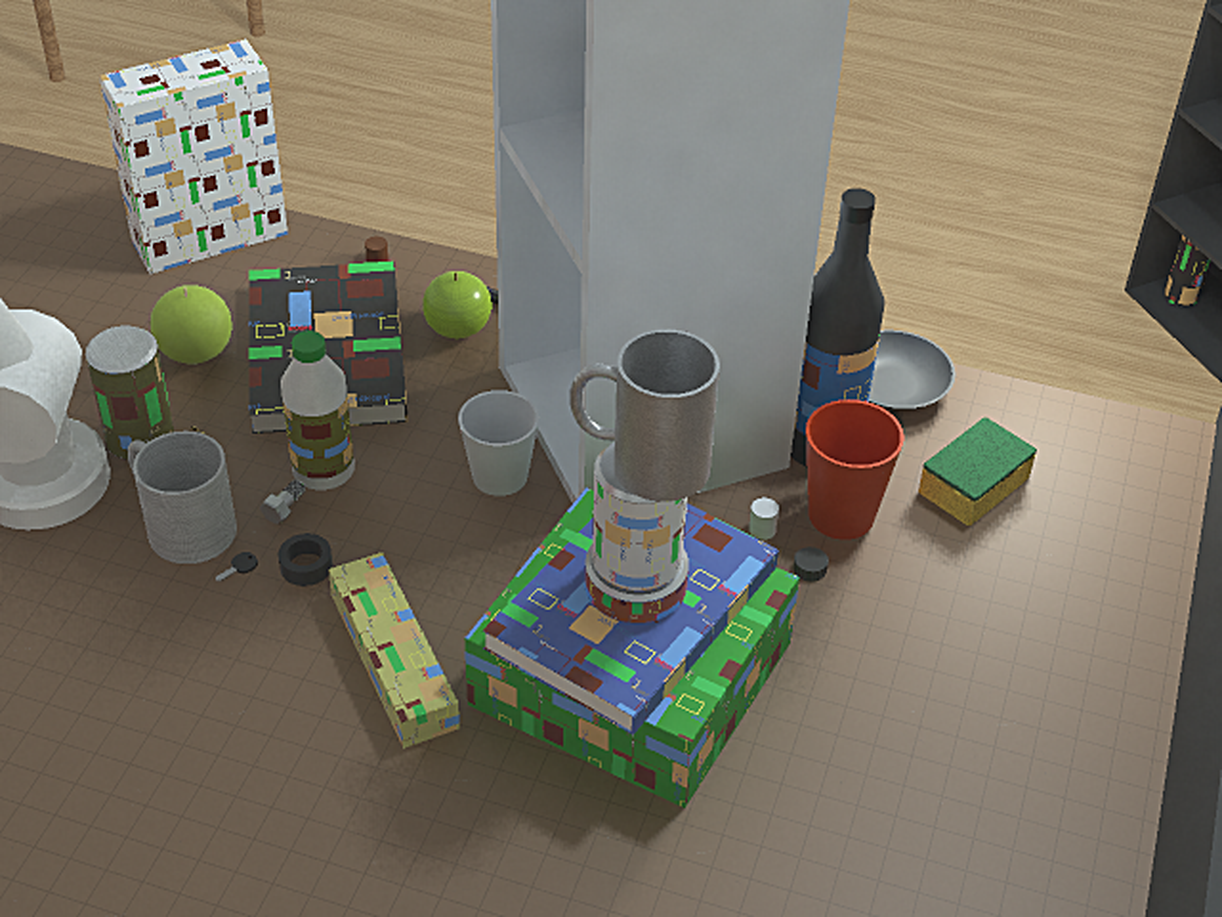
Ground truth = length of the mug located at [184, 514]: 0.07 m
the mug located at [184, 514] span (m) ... 0.07
